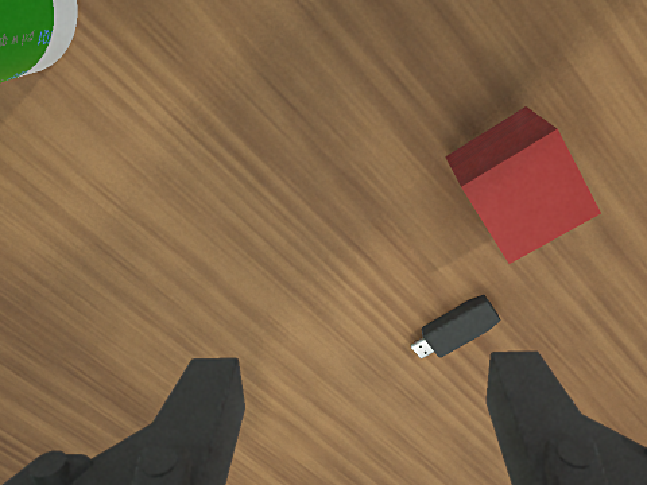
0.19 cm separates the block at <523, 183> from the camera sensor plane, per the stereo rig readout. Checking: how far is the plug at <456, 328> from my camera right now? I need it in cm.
Estimated at 20.8 cm.
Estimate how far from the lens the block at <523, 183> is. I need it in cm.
That 0.19 cm doesn't fit this picture. I'd estimate 15.8 cm.
